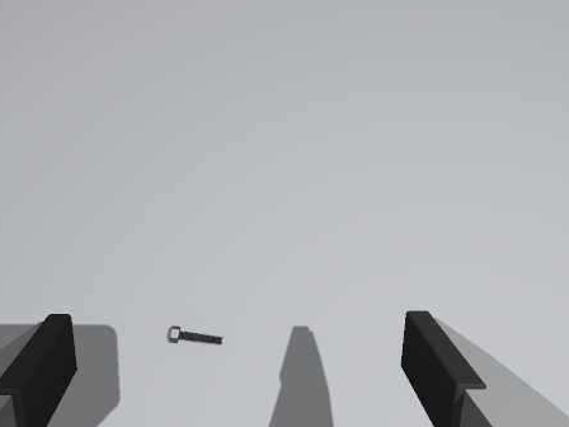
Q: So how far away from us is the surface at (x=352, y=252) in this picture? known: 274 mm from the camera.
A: Depth: 274 mm.
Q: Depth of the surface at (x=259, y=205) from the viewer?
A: That's 277 mm.
